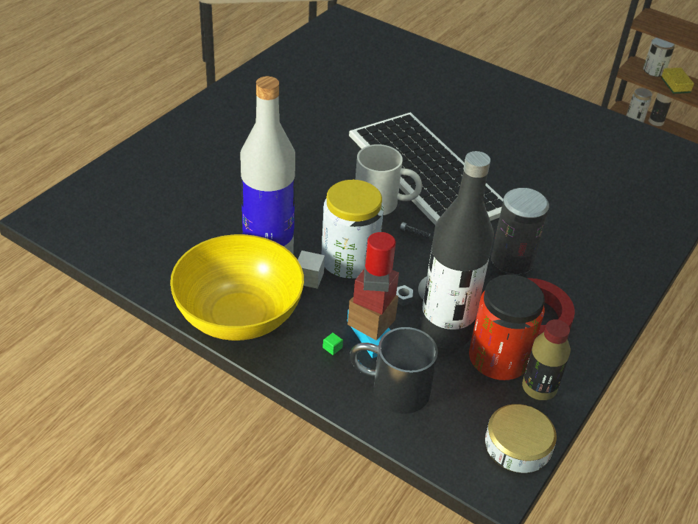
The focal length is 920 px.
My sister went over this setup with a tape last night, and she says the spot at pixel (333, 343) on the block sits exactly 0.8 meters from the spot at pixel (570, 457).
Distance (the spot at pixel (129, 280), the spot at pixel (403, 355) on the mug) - 0.31 meters
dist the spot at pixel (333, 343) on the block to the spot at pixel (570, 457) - 0.8 meters
